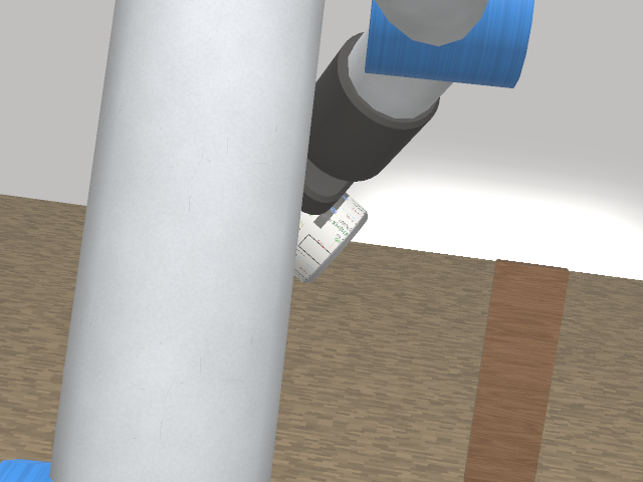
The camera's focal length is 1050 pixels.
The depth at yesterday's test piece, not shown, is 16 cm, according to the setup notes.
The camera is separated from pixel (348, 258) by 453 cm.
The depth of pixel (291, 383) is 313 cm.
